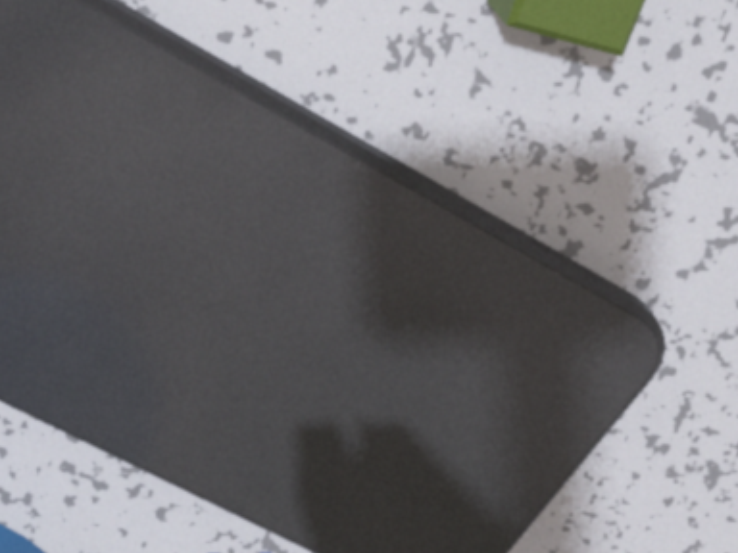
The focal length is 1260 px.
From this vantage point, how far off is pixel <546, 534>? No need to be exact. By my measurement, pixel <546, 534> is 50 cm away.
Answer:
50 cm
